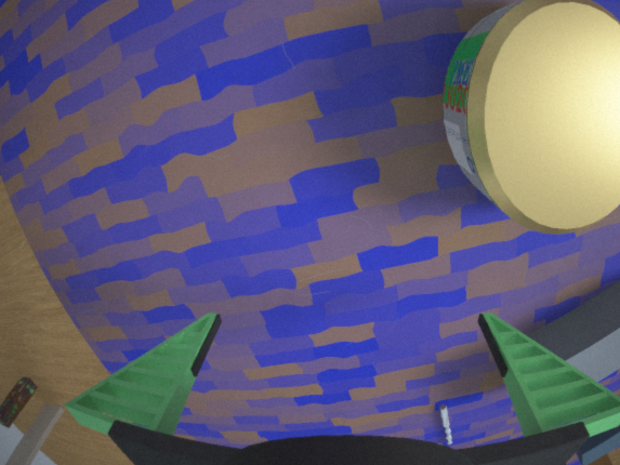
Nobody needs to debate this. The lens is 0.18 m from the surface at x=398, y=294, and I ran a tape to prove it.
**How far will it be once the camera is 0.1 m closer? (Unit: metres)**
0.08 m

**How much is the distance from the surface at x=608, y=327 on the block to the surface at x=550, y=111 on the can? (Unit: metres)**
about 0.16 m

